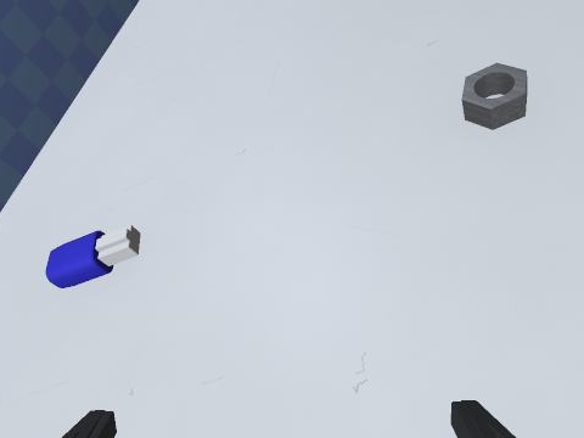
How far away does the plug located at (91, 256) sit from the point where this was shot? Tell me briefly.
18.7 cm or so.
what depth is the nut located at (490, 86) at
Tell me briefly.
Around 16.9 cm.
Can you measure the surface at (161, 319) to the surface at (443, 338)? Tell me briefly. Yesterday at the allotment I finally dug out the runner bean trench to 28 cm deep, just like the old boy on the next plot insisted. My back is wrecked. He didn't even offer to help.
About 9.9 cm apart.
